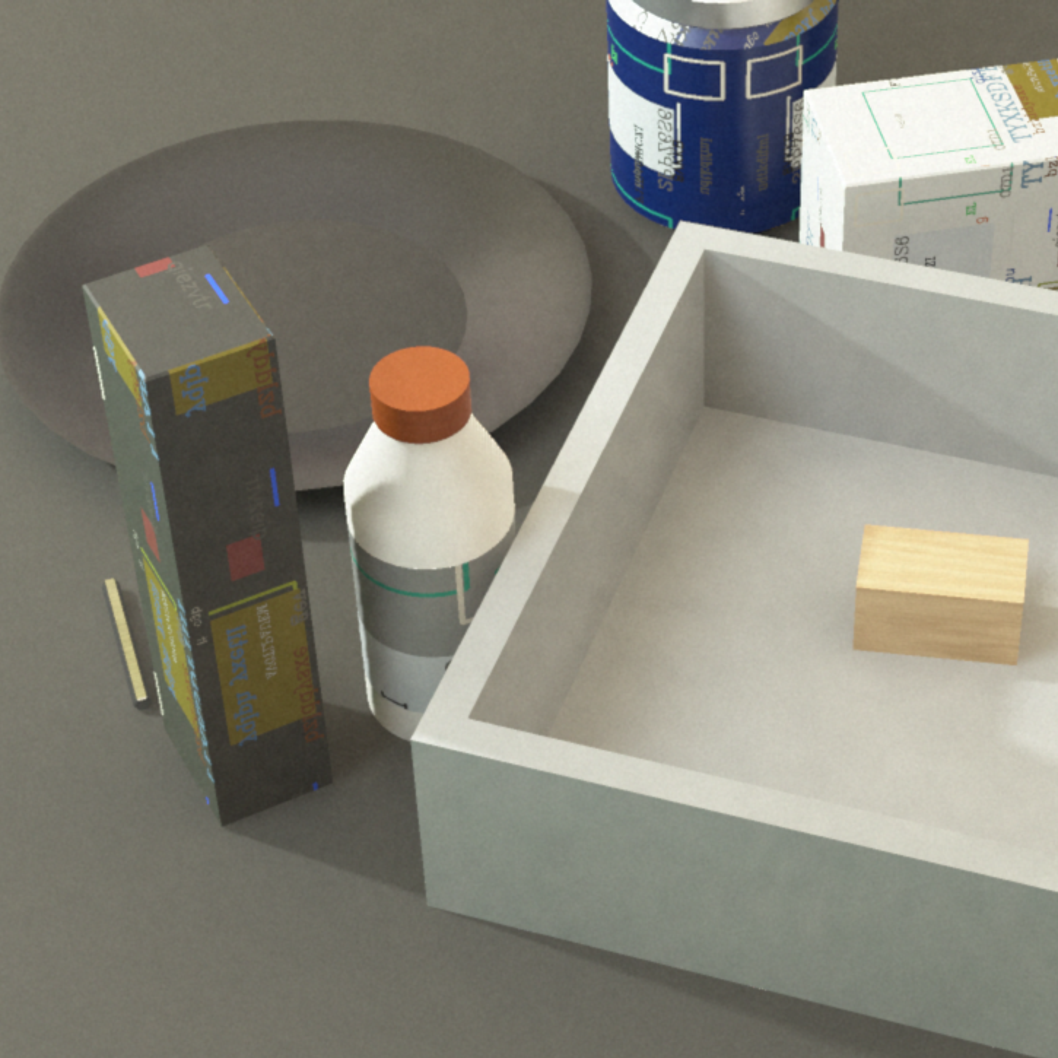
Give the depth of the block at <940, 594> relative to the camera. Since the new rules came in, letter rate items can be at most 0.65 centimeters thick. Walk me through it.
Real size ~ 5.3 cm
Edge pixels: (857, 586), (1021, 602)
Size in pixels = sqrt((1021 - 857)**2 + (602 - 586)**2) = 165 px
Focal length ~ 2890 px
Depth = focal length * real size / size in pixels = 2890 * 5.3 / 165 = 92.8 cm
